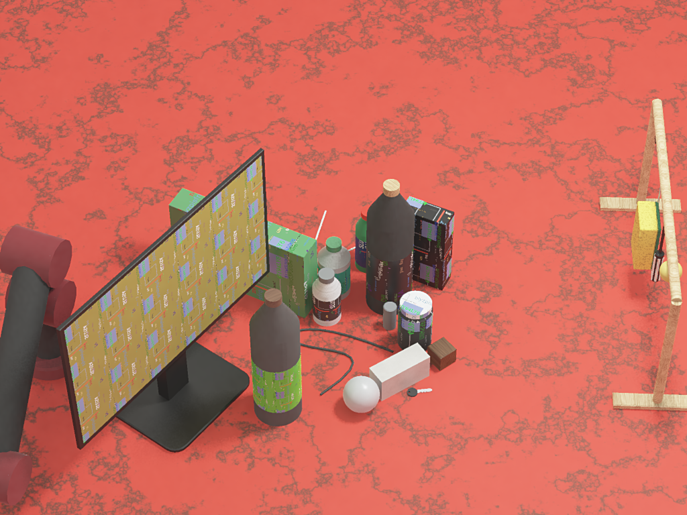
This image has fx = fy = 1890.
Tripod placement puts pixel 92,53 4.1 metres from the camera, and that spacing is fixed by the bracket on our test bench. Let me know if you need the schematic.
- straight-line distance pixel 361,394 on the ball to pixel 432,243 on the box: 0.34 metres
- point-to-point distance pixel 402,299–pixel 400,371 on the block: 0.13 metres
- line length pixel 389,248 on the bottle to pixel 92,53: 1 metre
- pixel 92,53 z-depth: 4.1 metres
